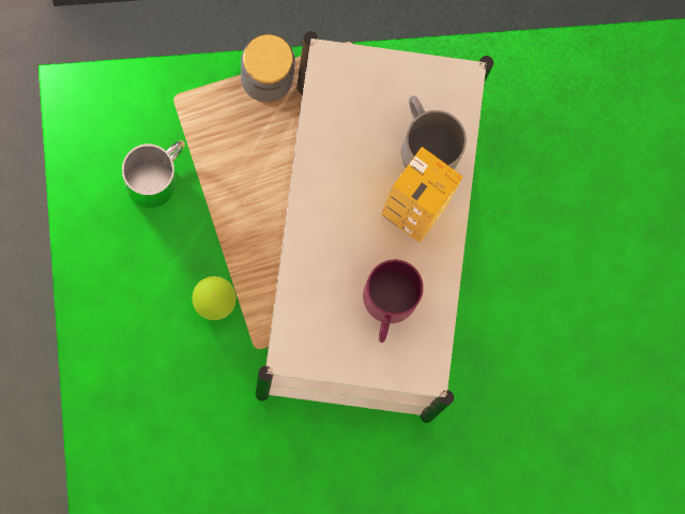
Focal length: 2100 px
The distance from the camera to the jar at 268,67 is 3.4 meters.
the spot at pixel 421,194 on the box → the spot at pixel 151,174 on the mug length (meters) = 0.68
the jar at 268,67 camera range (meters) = 3.4
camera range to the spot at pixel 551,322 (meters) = 3.49
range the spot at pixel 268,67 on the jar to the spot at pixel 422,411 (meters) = 0.61
